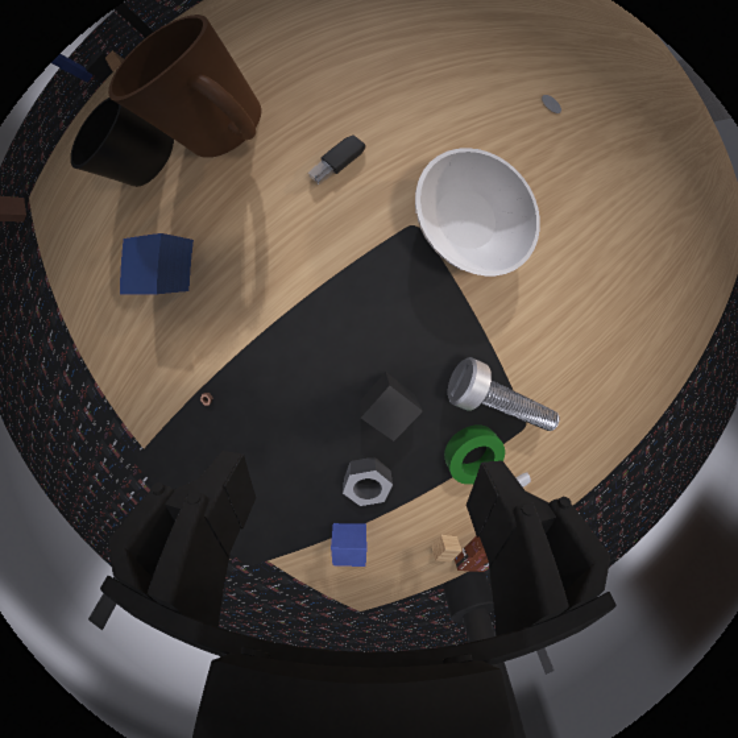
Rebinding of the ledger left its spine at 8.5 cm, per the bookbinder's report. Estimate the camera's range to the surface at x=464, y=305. About 19.9 cm from the camera.
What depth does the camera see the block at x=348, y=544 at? I'd say 23.2 cm.
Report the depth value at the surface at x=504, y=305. The surface at x=504, y=305 sits about 20 cm away.
